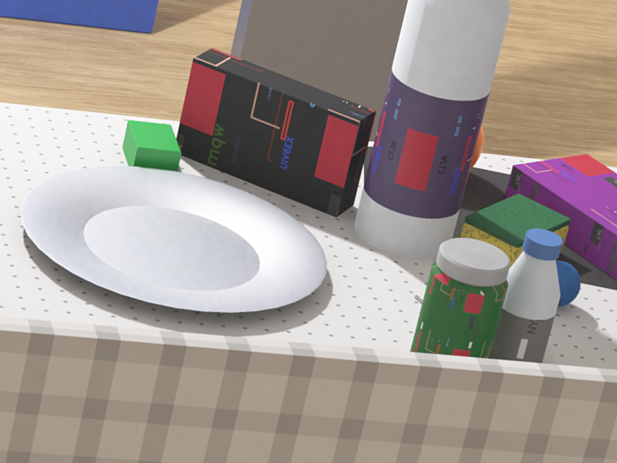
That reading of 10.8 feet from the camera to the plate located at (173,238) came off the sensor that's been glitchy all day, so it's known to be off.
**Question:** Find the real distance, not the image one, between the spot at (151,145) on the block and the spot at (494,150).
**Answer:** Approx. 6.9 feet

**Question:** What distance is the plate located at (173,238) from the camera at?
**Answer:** Approx. 9.1 feet

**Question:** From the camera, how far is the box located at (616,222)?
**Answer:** Approx. 9.6 feet

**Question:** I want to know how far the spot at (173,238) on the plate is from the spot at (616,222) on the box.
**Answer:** Approx. 1.4 feet

